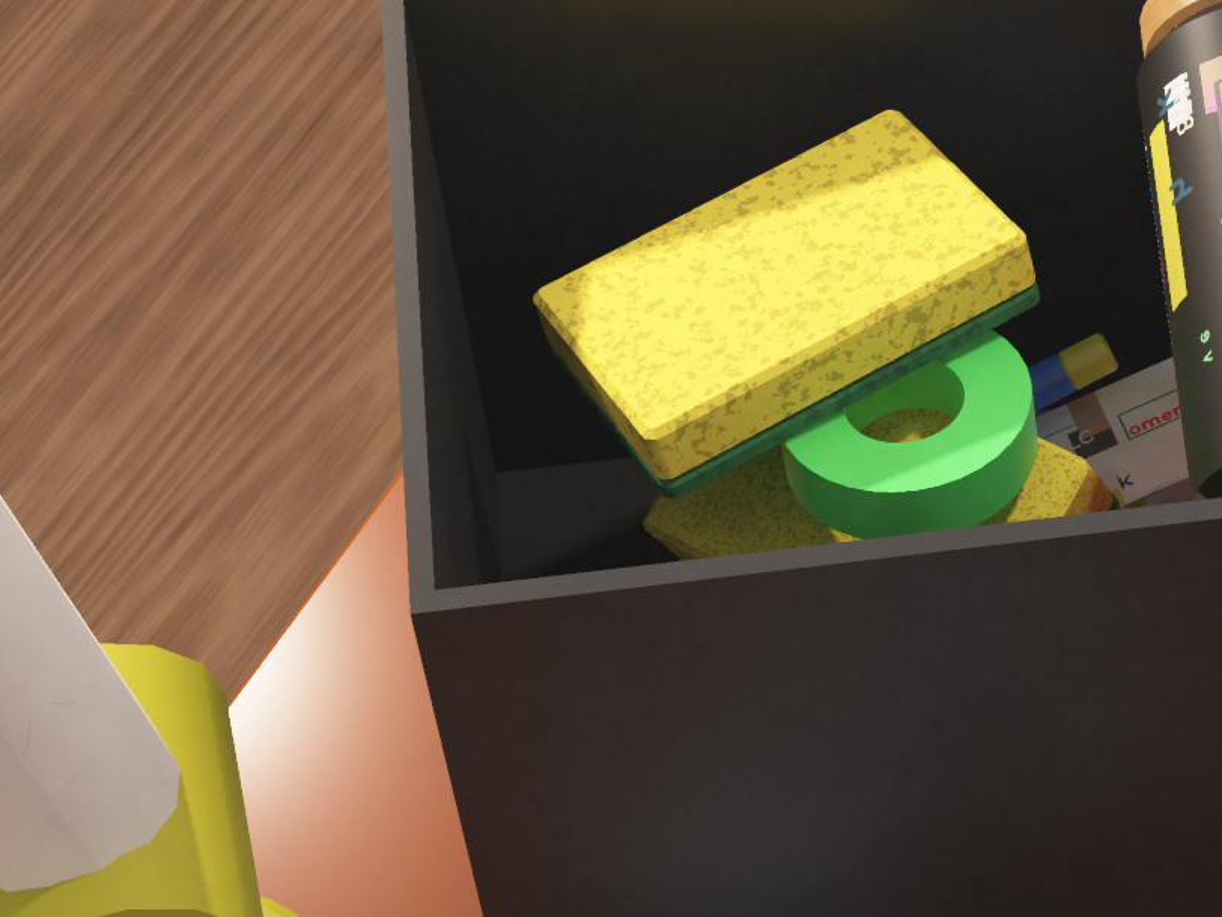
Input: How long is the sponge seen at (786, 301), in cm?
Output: about 11.6 centimeters
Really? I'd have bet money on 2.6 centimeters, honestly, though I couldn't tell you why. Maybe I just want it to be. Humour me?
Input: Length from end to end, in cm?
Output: about 11.6 centimeters
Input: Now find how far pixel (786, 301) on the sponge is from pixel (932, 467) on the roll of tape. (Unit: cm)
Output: about 5.9 centimeters
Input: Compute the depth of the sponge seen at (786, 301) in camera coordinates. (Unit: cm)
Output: about 92.1 centimeters
